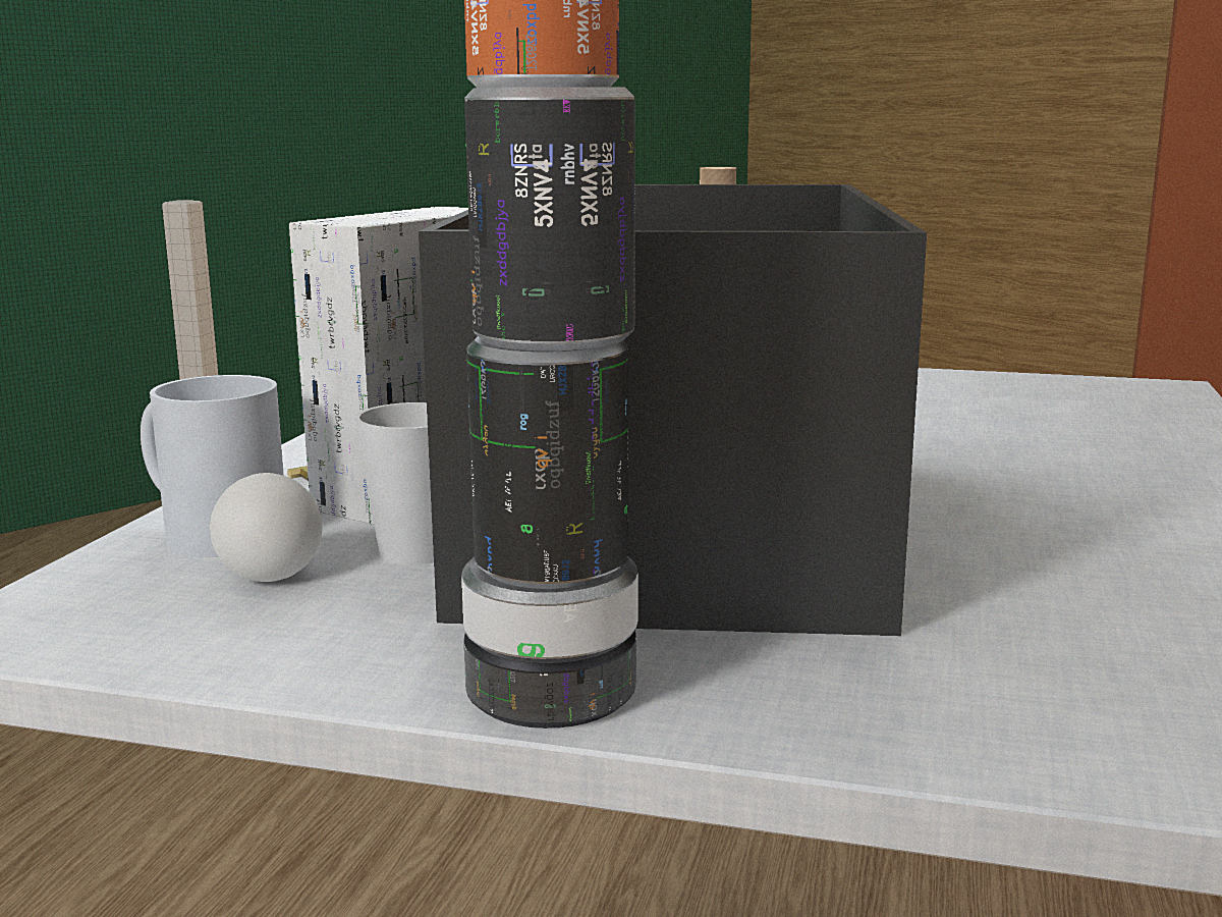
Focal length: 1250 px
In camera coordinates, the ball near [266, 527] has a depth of 74 centimeters.
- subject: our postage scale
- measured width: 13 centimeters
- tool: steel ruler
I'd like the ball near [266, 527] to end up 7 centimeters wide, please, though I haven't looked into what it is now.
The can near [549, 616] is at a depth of 57 centimeters.
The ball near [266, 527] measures 6 centimeters across.
